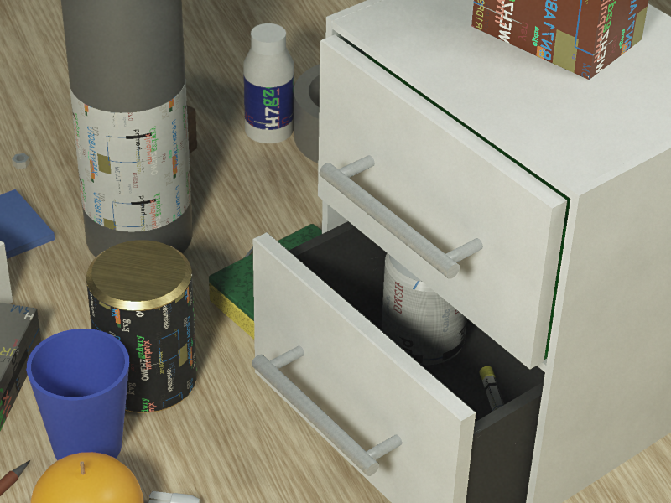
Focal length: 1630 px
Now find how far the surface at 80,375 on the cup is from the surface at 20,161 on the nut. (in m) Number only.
0.313

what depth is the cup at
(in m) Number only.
1.157

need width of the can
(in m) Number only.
0.07

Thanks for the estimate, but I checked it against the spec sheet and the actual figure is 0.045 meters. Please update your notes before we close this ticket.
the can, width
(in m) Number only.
0.045

